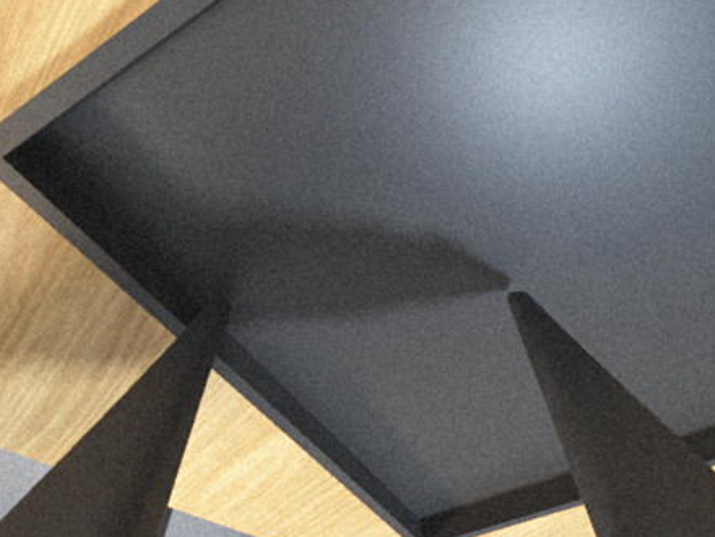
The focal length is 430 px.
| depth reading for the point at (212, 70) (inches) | 3 |
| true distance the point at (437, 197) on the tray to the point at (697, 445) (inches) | 5 |
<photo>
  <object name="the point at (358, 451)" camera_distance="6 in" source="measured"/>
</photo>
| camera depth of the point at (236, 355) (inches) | 5 |
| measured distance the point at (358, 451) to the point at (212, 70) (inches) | 5 |
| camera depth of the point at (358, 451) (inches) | 6 |
